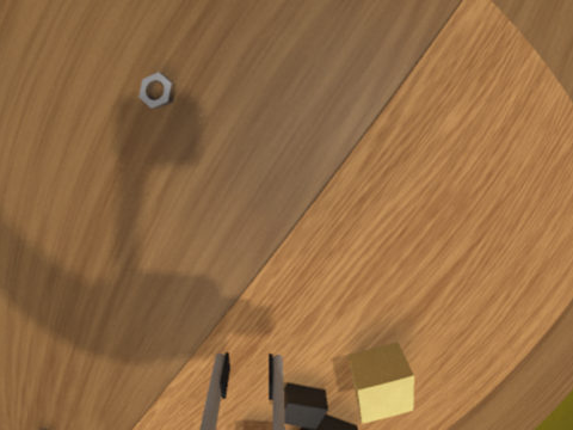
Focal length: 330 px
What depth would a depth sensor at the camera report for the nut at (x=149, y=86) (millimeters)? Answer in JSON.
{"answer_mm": 148}
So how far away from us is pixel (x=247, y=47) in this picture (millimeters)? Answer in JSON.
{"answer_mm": 148}
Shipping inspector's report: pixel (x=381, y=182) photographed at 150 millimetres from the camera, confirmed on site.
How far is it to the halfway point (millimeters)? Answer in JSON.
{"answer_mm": 75}
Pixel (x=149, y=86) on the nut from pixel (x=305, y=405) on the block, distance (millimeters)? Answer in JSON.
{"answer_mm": 186}
